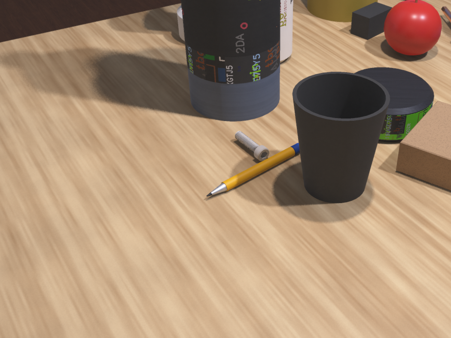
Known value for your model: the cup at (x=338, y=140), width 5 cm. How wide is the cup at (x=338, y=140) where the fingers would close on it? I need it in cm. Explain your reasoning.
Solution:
True size = 5.0 cm (given)
There's nothing to calculate: the width is 5.0 cm.
